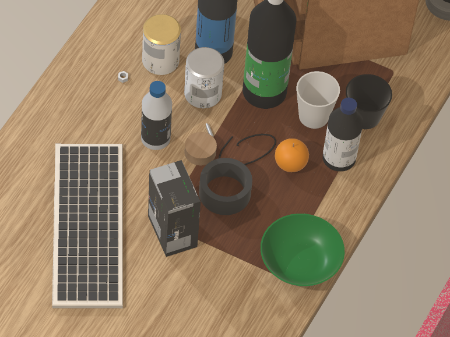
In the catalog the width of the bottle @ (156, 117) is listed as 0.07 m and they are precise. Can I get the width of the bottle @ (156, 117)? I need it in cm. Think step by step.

True size = 7.0 cm, as given
No estimate is needed, so the answer is 7.0 cm.
